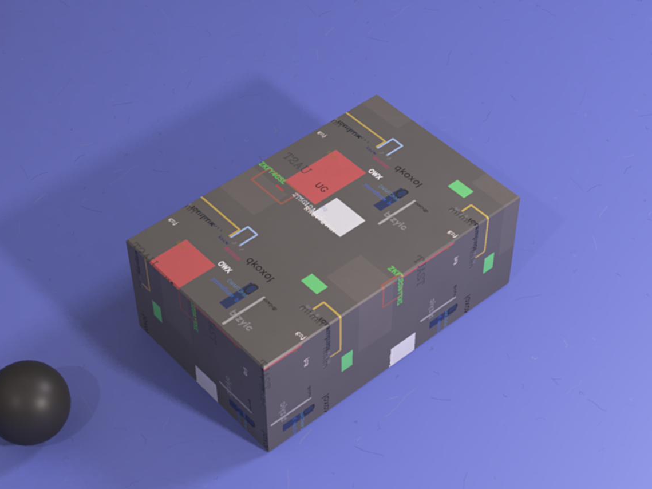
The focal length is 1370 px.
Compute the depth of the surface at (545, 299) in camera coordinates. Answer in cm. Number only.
70.8
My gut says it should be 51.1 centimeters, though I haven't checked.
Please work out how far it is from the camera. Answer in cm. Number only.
70.8
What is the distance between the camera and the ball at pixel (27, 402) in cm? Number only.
62
